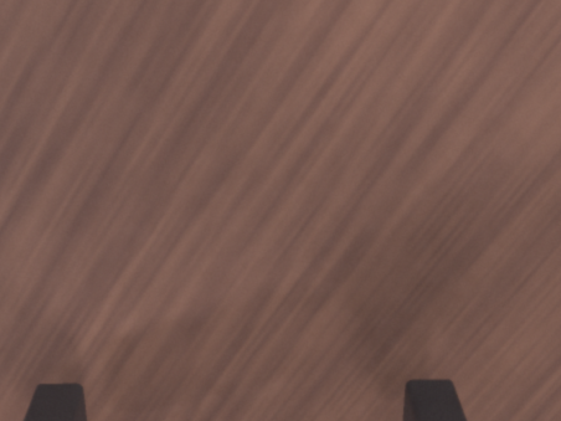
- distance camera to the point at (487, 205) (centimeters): 16.4
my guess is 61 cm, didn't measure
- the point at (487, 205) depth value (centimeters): 16.4
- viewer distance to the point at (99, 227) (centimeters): 16.1
